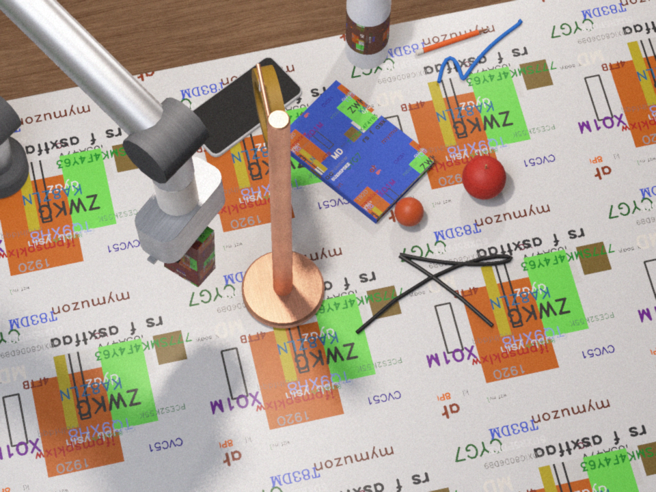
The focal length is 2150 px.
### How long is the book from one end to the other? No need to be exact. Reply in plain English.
Along its longest axis, the book measures 0.2 m.

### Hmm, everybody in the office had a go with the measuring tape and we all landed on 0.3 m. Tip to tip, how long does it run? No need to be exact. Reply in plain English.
The overall length of the book works out to 0.3 m.

